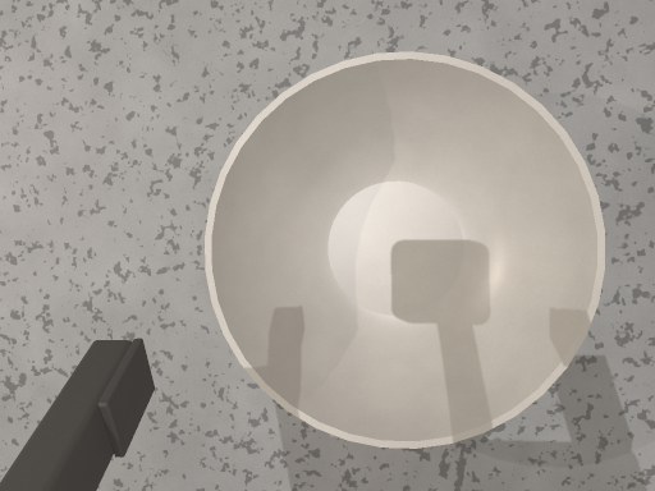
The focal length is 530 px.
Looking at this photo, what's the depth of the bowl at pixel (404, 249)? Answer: The z-distance from the camera to the bowl at pixel (404, 249) is 26.1 cm.
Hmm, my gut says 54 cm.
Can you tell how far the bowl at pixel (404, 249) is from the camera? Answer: The bowl at pixel (404, 249) sits 26.1 cm from the camera.
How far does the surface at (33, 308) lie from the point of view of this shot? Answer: The depth of the surface at (33, 308) is 28.8 cm.
